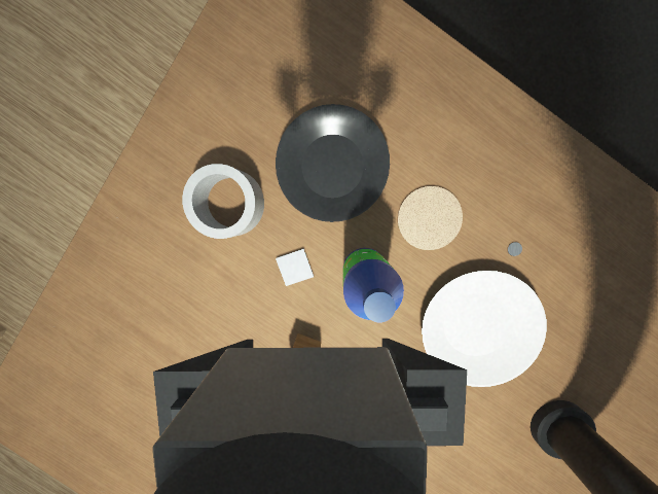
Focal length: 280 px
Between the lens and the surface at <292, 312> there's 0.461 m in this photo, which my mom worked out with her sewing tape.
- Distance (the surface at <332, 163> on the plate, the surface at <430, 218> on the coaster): 0.169 m
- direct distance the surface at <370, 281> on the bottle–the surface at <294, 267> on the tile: 0.179 m
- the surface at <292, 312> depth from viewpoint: 0.461 m
